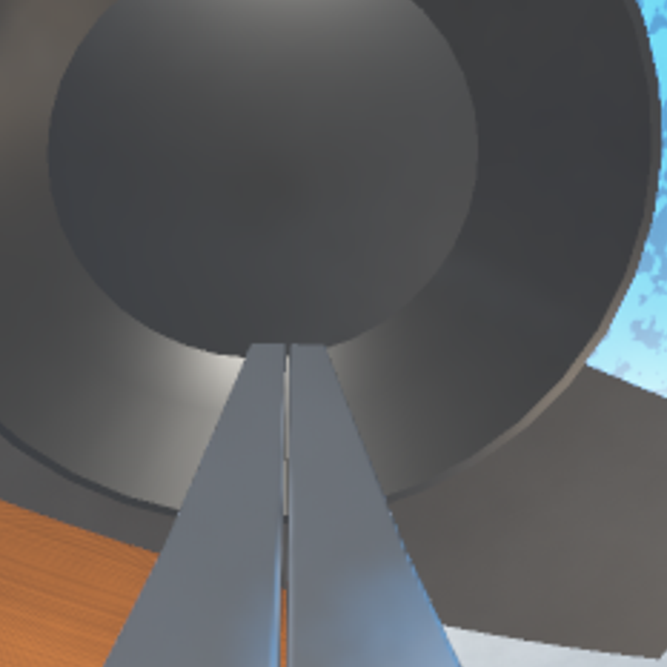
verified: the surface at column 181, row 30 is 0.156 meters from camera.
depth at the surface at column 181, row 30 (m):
0.156
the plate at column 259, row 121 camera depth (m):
0.167
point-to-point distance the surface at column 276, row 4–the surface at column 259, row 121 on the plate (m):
0.025
